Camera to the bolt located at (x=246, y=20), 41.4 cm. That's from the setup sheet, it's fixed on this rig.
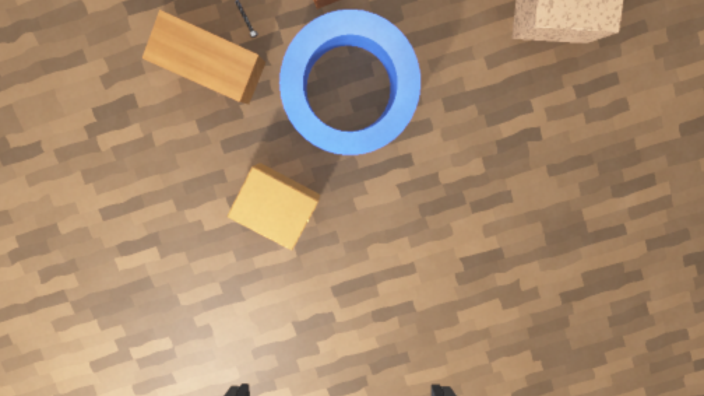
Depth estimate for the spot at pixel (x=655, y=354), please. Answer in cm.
48.3 cm.
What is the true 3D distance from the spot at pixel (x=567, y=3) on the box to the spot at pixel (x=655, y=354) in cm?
37 cm.
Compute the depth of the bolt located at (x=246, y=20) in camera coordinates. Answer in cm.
41.4 cm.
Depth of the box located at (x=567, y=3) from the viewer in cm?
37.8 cm.
